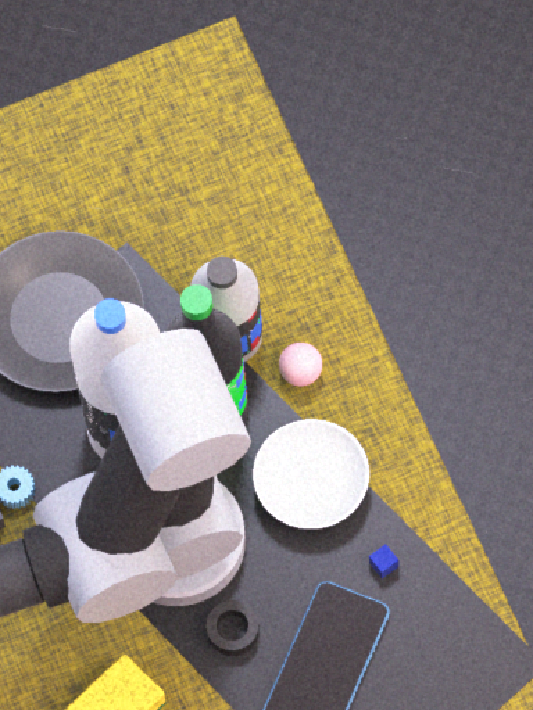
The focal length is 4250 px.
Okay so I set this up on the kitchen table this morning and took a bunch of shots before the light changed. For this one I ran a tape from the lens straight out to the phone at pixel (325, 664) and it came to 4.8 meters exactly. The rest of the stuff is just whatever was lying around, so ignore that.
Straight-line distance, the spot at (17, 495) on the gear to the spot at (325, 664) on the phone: 0.41 meters.
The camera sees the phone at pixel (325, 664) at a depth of 4.8 meters.
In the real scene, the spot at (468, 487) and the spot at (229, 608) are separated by 0.9 meters, point to point.
